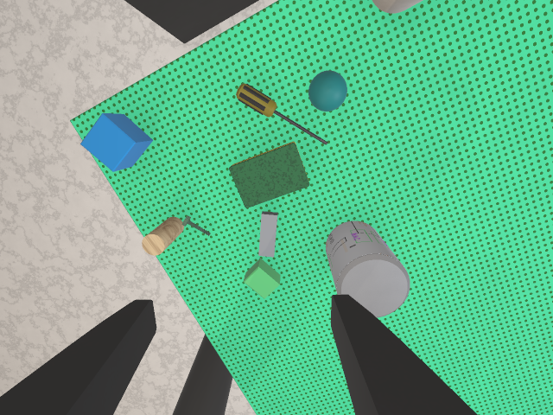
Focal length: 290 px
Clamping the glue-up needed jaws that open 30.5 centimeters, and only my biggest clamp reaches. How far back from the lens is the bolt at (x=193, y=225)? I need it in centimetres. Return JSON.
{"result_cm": 39.7}

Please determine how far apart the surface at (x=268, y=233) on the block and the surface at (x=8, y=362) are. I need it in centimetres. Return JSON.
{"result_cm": 222.1}

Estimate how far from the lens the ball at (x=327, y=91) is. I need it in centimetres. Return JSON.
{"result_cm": 31.1}

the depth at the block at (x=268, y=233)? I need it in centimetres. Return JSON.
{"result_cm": 39.1}

